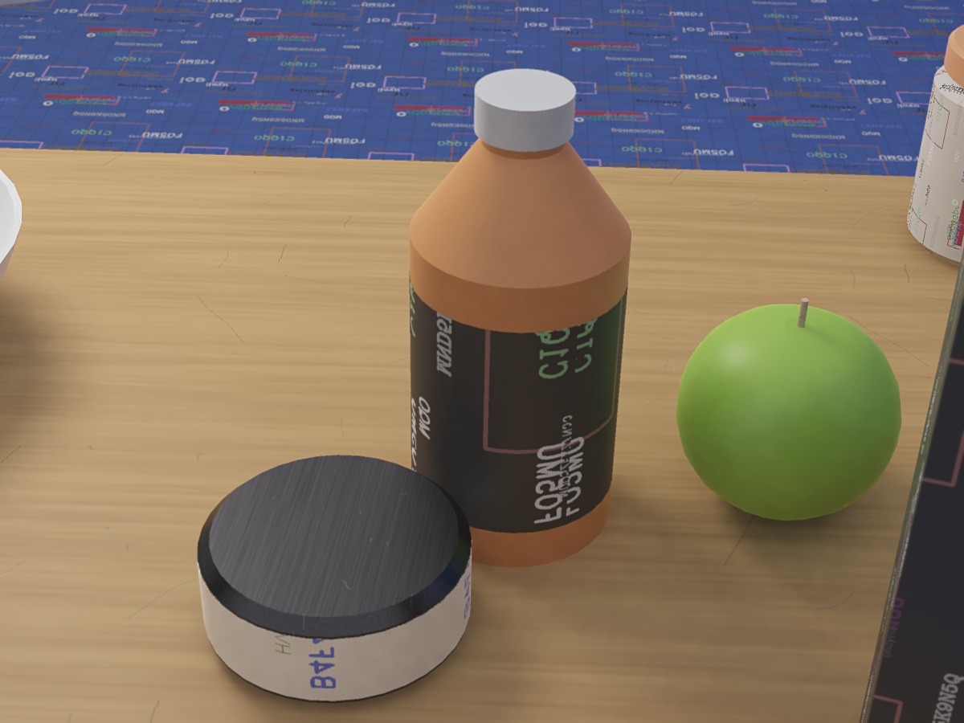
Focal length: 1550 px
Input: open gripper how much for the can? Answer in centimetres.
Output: 8.2cm wide.
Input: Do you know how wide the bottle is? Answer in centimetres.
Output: Maybe 6.8cm.
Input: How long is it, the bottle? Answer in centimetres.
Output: 16.5cm.
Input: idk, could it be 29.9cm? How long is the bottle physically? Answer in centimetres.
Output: Around 16.5cm long.
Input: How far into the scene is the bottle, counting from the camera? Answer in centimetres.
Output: It's roughly 46.7cm from the lens.
